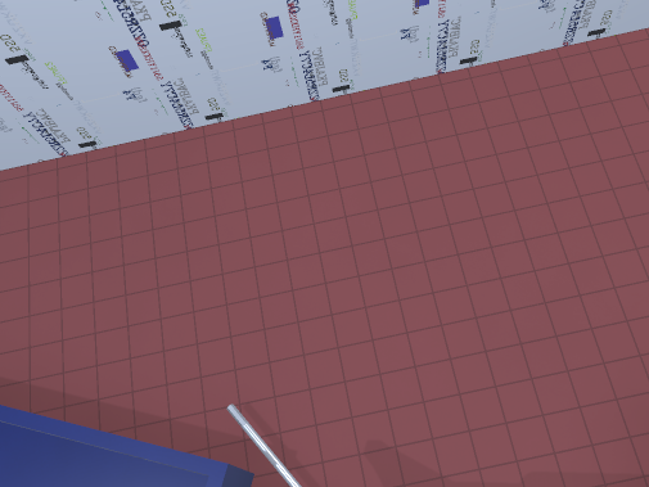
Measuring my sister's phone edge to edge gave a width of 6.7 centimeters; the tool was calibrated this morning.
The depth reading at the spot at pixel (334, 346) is 27.6 centimeters.
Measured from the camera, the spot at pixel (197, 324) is 28.7 centimeters away.
